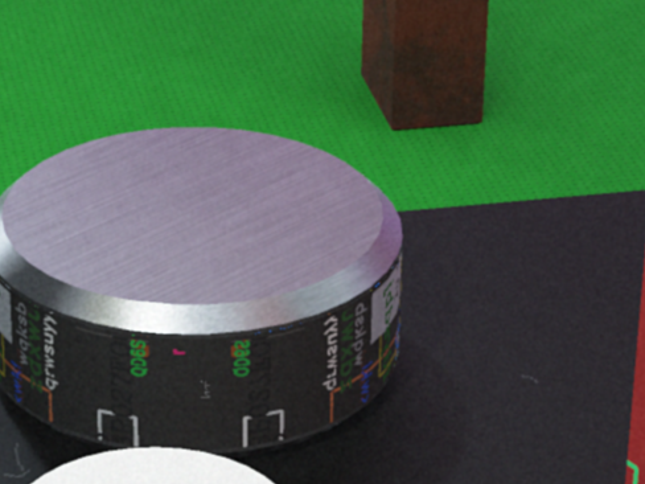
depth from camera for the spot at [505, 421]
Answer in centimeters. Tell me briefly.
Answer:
Approximately 54 cm.
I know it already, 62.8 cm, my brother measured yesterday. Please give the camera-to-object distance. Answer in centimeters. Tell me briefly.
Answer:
From what you told me, 62.8 cm.
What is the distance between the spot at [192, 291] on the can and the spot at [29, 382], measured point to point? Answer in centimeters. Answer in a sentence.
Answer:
It comes to 4.7 cm.
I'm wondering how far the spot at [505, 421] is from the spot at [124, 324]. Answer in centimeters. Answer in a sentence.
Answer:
I get 9.7 cm.
